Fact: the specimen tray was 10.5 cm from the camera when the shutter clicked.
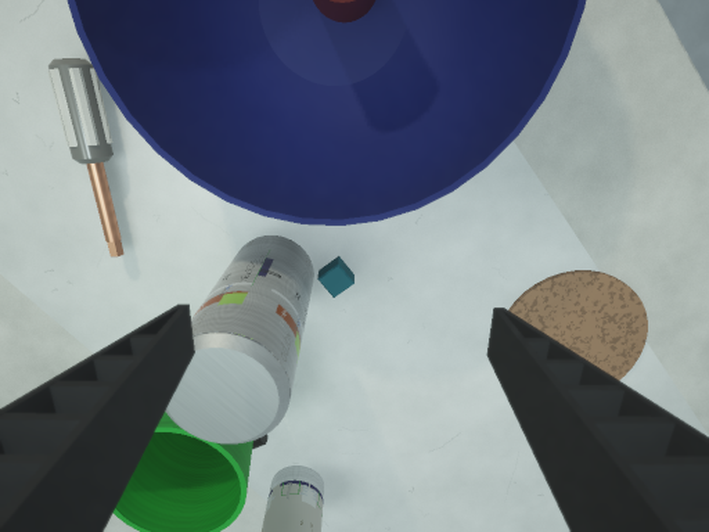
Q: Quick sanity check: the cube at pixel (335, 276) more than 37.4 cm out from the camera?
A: no
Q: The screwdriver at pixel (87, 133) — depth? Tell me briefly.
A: About 25.2 cm from the camera.
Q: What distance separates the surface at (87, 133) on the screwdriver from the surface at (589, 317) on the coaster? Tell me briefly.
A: Roughly 33.1 cm.
